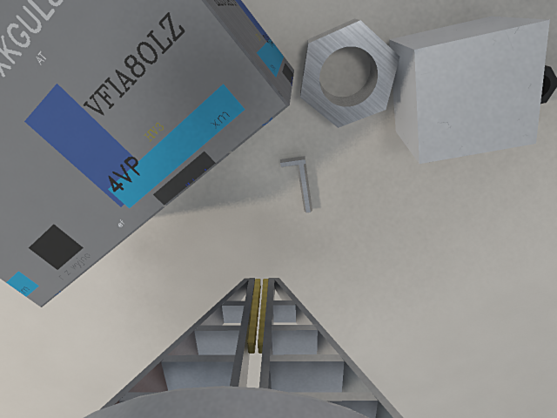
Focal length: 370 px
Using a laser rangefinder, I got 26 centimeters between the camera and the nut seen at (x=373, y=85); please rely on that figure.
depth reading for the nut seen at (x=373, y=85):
26 centimeters.
